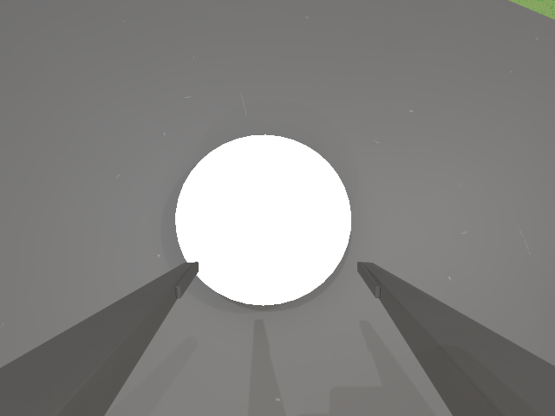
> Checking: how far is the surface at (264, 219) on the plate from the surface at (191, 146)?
9.6 centimeters.
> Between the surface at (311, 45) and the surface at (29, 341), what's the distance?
35.7 centimeters.
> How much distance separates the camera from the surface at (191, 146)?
30.2 centimeters.
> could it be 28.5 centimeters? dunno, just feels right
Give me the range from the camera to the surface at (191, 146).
30.2 centimeters.
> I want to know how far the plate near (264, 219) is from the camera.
28.2 centimeters.
